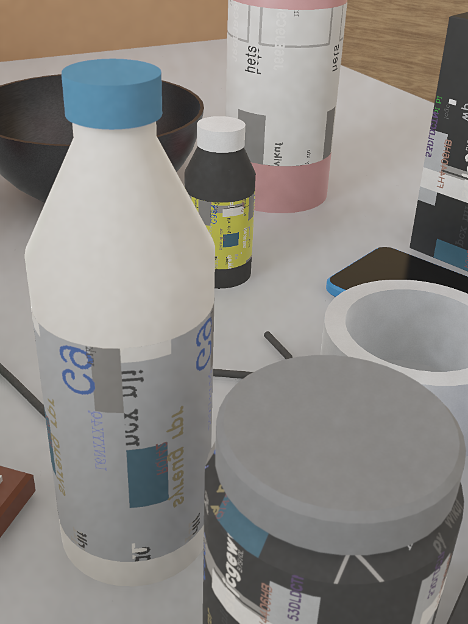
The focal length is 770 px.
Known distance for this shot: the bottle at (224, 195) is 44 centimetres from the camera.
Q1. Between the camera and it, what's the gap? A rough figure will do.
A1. 44 centimetres

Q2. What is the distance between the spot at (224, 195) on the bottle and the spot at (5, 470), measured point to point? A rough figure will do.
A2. 20 centimetres

